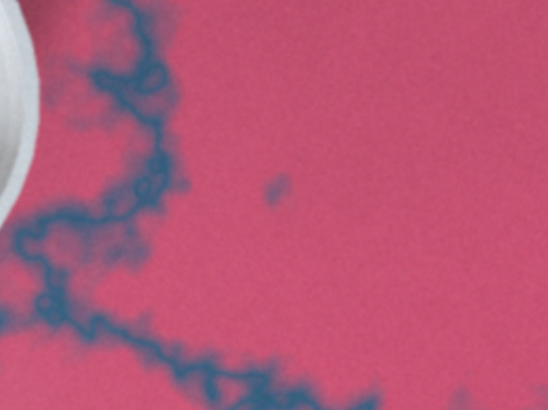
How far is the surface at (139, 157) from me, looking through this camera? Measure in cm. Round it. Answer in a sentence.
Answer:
The distance from the camera to the surface at (139, 157) is 22cm.
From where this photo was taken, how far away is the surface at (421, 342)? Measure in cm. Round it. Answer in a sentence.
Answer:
The camera sees the surface at (421, 342) at a depth of 25cm.
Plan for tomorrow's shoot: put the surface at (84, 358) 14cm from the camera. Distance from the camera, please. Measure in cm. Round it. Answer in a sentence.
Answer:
The distance between the lens and the surface at (84, 358) is 22cm.
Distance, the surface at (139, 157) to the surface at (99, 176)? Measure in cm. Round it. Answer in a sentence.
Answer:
As the crow flies, the surface at (139, 157) to the surface at (99, 176) is 1cm.
